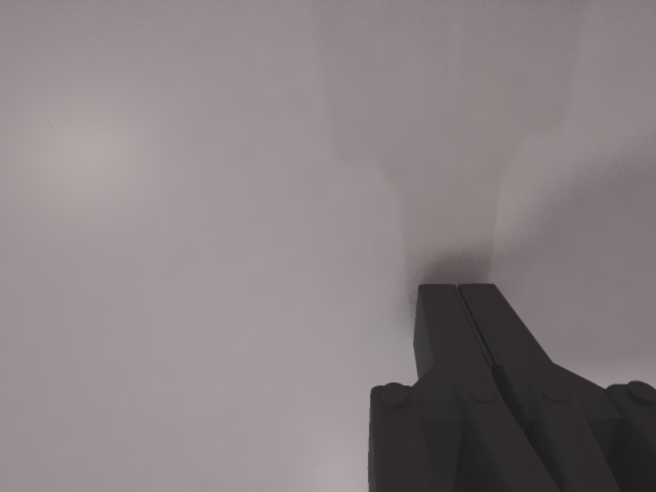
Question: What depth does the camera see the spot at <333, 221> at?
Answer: 106mm

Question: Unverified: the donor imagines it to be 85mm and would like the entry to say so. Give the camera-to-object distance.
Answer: 106mm

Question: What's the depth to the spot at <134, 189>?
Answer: 100mm

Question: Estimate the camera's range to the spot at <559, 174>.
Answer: 106mm

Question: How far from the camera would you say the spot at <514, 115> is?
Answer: 99mm

